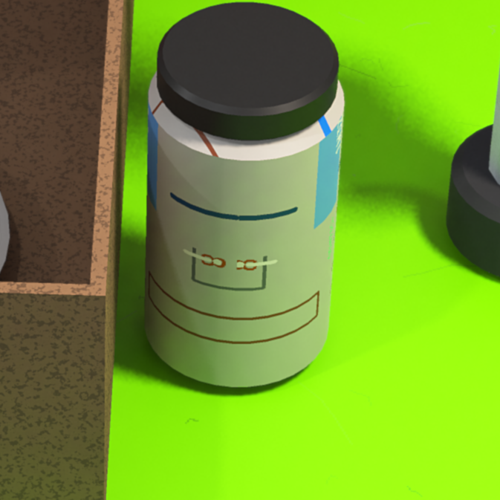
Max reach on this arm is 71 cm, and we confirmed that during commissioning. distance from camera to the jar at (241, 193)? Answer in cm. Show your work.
Physical size ≈ 7.0 cm
Edge pixels: (146, 189), (337, 199)
Size in the image = √((337 - 146)² + (199 - 189)²) = 191 px
Focal length ≈ 3160 px
Depth = focal length × physical size / size in the image = 3160 × 7.0 / 191 = 115.8 cm
